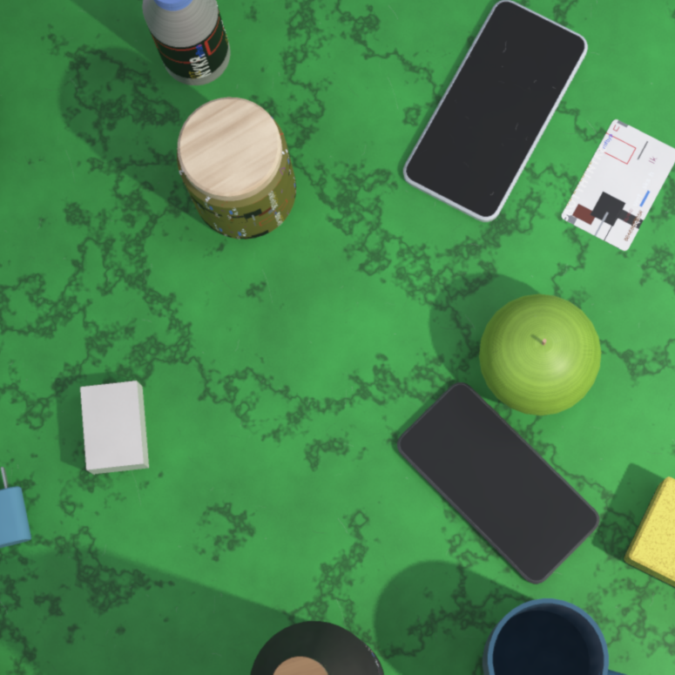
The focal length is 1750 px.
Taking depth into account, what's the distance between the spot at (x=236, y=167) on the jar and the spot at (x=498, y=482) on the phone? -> Close to 28.5cm.
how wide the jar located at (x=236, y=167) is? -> Looks like 7.2cm.
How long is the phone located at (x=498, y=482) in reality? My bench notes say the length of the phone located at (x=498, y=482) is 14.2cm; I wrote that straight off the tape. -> From what you told me, 14.2cm.
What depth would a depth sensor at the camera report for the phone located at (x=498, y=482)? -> Depth: 122.1cm.
